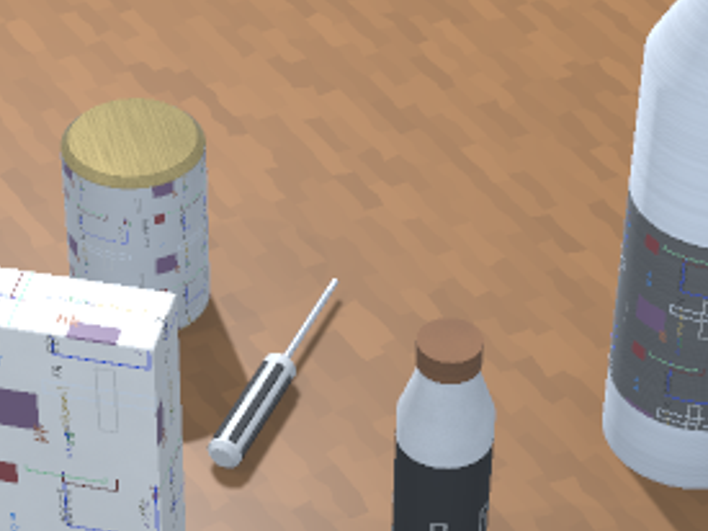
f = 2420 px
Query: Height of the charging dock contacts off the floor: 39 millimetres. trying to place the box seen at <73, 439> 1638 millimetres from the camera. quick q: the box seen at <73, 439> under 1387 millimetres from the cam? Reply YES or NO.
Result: YES
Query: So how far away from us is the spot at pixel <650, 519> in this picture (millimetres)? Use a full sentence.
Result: Along the camera's viewing axis, the spot at pixel <650, 519> is 1193 millimetres out.
